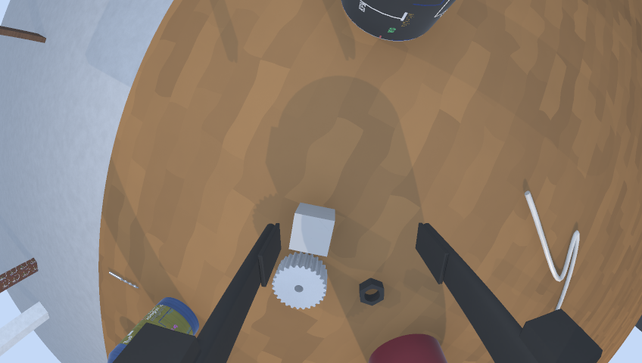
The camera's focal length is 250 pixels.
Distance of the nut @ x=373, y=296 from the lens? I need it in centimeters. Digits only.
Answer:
19
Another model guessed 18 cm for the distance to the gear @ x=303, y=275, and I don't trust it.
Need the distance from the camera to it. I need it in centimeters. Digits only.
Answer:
17
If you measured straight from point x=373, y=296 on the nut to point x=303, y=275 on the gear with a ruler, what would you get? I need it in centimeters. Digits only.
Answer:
7
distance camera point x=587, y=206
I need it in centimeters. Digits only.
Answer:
17
